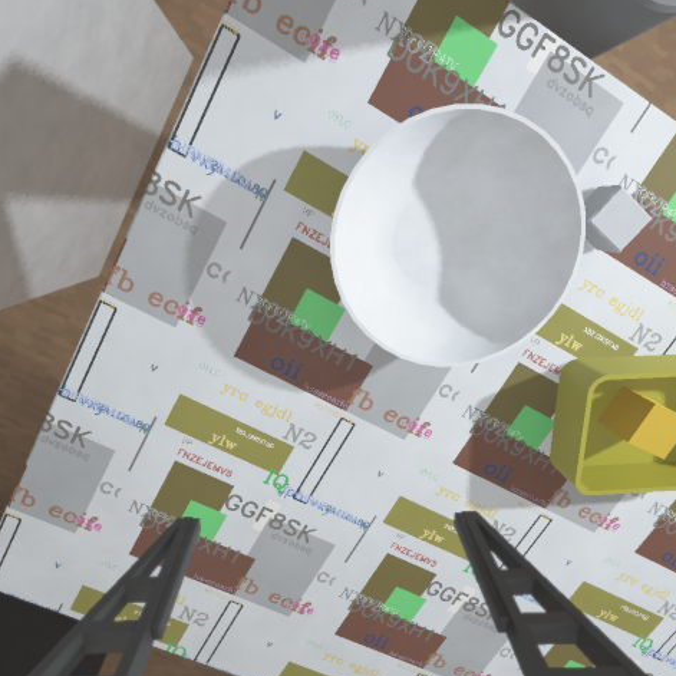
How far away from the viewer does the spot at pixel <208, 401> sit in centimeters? 35.9
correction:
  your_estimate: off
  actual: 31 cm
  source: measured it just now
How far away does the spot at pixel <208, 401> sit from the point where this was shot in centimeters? 31
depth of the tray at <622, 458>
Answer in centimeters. 35
